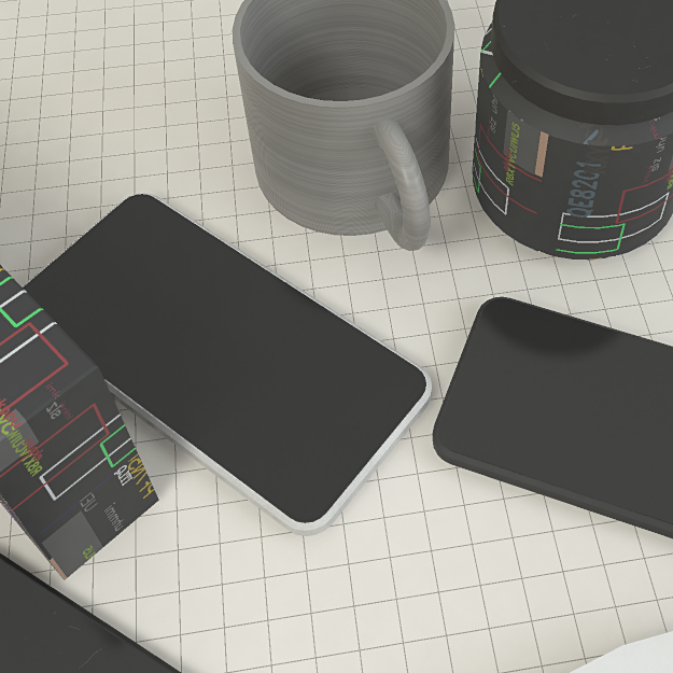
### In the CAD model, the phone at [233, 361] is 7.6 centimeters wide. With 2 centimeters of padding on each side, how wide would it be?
11.6 centimeters

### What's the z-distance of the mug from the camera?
47.4 centimeters

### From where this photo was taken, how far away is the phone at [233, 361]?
39.5 centimeters

